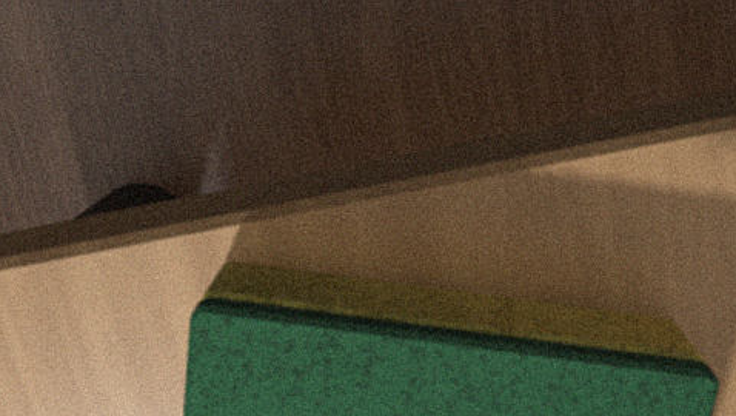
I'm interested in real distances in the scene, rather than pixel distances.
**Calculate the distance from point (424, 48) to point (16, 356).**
637 millimeters.

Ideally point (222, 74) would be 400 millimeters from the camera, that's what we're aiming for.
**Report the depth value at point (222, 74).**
799 millimeters.

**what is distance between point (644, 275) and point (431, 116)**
635 millimeters.

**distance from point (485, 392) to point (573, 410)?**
15 millimeters.

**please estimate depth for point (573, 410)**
149 millimeters.

